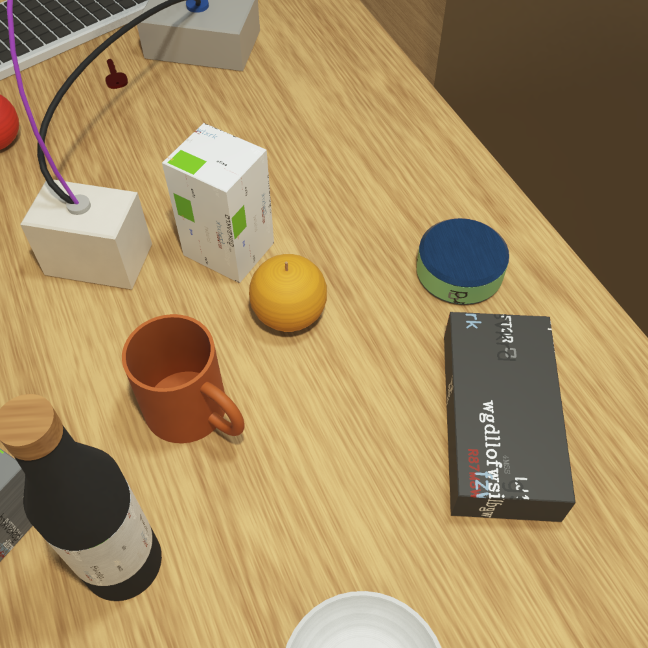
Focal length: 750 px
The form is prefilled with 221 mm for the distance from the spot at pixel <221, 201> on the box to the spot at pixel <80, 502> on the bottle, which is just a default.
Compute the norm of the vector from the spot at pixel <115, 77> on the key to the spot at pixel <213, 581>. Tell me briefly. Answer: I get 619 mm.
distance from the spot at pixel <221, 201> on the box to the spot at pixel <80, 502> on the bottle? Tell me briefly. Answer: I get 298 mm.
